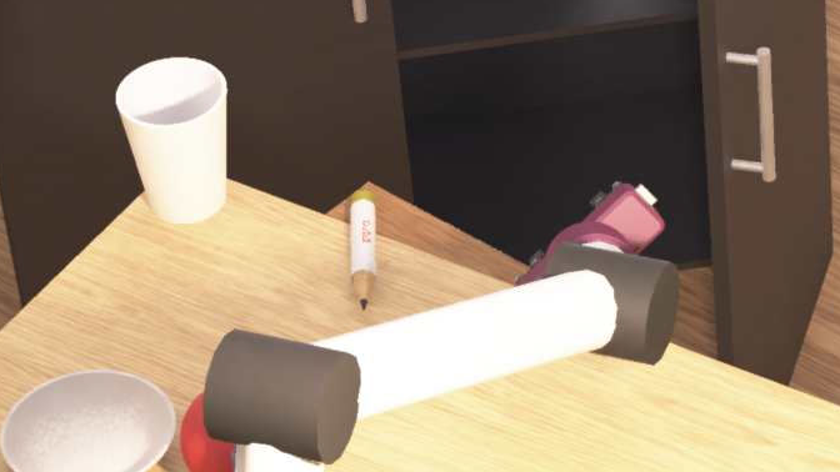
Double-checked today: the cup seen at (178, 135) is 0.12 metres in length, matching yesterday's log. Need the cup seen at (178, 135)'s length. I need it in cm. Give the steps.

Real size ≈ 12.0 cm (as stated)
No estimate is needed, so the answer is 12.0 cm.
